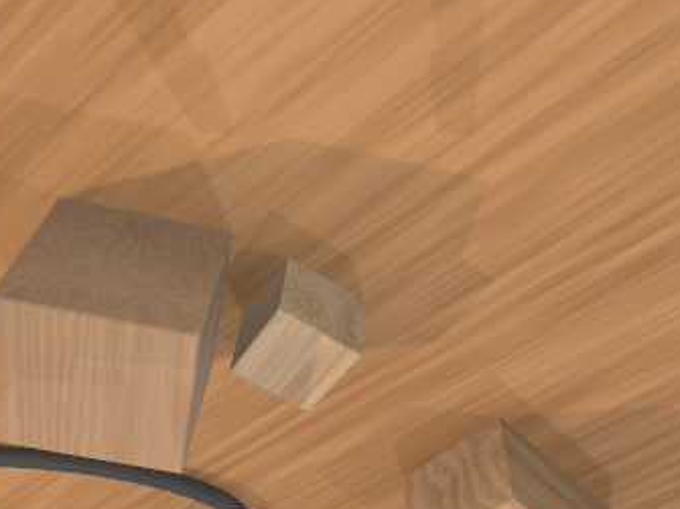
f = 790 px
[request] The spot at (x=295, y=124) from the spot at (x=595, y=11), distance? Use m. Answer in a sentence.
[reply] A string stretched from the spot at (x=295, y=124) to the spot at (x=595, y=11) would measure 0.071m.
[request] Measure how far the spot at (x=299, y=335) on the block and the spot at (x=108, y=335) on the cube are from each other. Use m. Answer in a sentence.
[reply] In the real scene, the spot at (x=299, y=335) on the block and the spot at (x=108, y=335) on the cube are separated by 0.046m, point to point.
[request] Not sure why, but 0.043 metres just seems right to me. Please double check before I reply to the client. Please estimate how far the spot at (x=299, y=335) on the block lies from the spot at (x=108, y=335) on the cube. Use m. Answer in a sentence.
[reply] Measured in 3D, the distance from the spot at (x=299, y=335) on the block to the spot at (x=108, y=335) on the cube is 0.046m.
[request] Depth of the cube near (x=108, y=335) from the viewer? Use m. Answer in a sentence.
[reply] The range from the camera to the cube near (x=108, y=335) is 0.17m.
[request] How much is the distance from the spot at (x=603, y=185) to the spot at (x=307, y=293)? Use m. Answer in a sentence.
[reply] As the crow flies, the spot at (x=603, y=185) to the spot at (x=307, y=293) is 0.078m.
